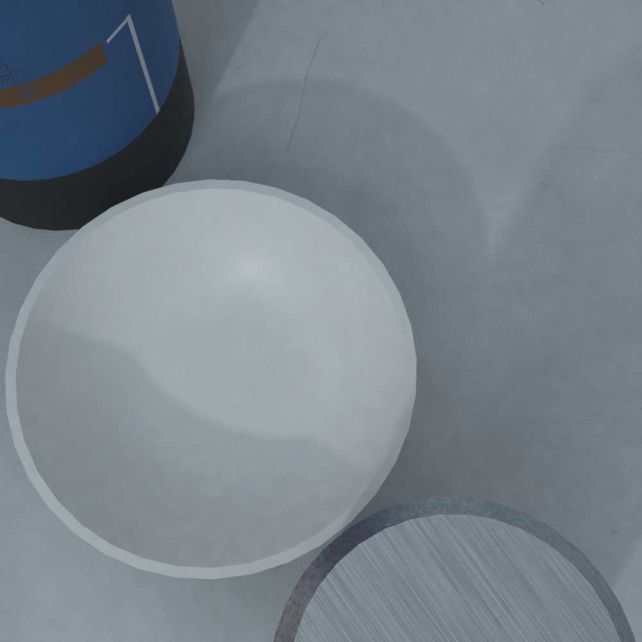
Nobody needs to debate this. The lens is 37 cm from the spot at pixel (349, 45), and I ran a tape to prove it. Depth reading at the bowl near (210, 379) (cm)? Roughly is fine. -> Approx. 33 cm.
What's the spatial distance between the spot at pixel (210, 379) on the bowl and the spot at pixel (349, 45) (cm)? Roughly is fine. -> Approx. 13 cm.
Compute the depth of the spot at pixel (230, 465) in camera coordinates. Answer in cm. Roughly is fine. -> Approx. 32 cm.
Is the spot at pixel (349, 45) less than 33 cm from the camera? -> No.
